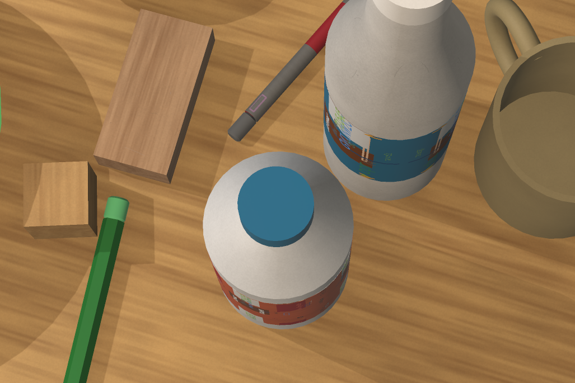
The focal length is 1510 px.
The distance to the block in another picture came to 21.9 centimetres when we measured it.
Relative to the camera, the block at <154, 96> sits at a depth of 72.1 centimetres.
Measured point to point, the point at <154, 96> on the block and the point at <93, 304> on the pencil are 10.3 centimetres apart.
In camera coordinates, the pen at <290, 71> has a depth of 73.4 centimetres.
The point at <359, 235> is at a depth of 72.3 centimetres.
